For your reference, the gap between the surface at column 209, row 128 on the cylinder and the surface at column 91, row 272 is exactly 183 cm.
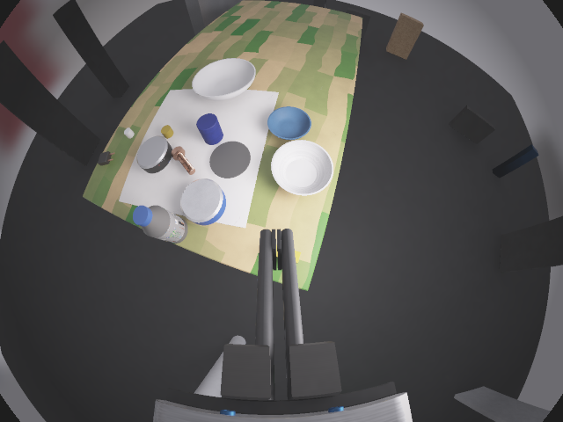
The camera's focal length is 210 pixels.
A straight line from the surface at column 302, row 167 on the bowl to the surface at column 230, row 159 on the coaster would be 15 cm long.
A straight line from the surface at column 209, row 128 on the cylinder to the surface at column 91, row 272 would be 183 cm long.
